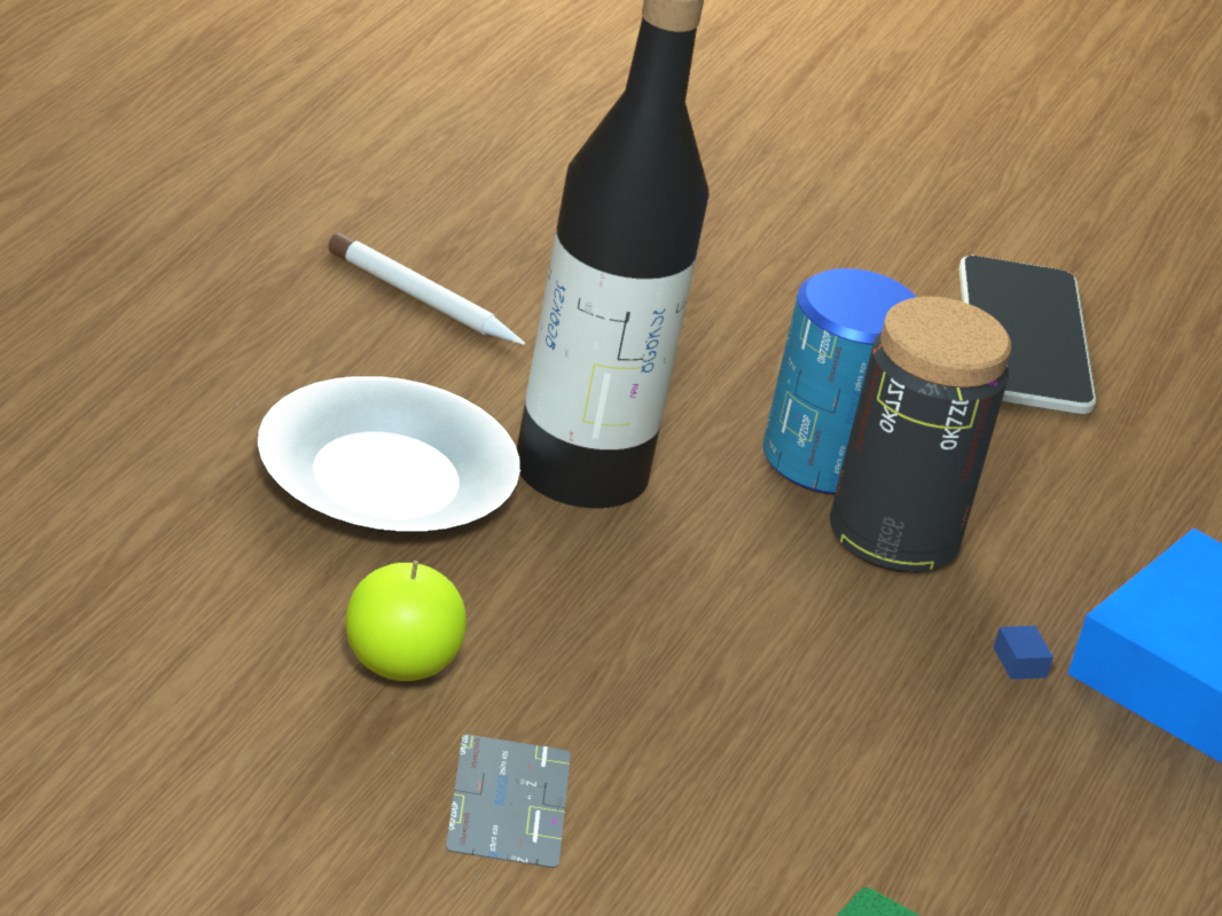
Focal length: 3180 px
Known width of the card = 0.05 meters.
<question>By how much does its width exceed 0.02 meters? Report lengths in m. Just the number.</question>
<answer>0.03</answer>
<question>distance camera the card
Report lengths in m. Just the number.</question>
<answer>1.42</answer>
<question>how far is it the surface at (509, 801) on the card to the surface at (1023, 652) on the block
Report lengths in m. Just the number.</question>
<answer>0.29</answer>
